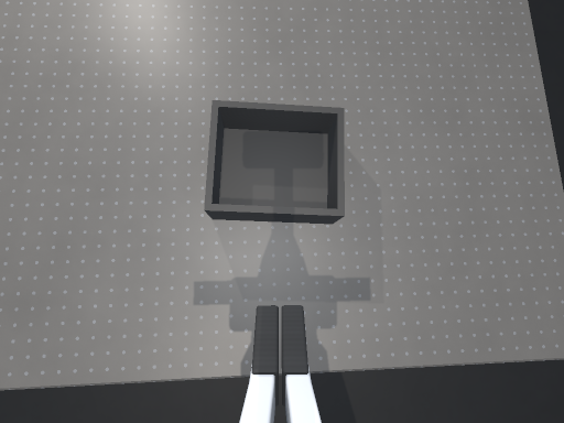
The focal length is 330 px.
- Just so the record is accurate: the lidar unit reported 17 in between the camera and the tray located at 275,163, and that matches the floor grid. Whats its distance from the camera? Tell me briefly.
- Based on your figure, 17 in.
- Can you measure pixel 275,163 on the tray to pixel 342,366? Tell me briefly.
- It comes to 10 in.
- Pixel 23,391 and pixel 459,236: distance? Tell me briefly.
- 60 in
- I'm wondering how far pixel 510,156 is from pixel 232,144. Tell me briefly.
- Straight line: 15 in.
